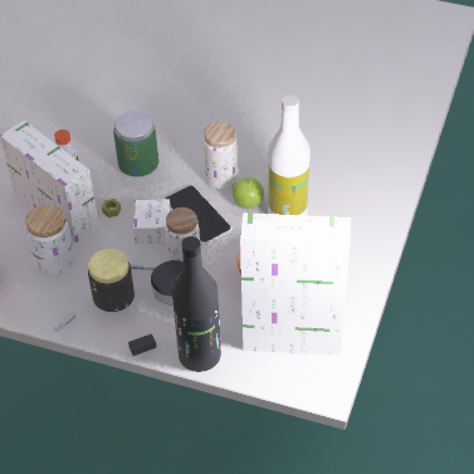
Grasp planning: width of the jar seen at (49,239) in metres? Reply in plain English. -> About 0.07 m.
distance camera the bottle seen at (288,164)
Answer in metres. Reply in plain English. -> Depth: 2.05 m.
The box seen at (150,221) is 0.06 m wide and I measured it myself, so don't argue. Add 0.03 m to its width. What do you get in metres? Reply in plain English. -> Going by the figure you gave, it's 0.09 m.
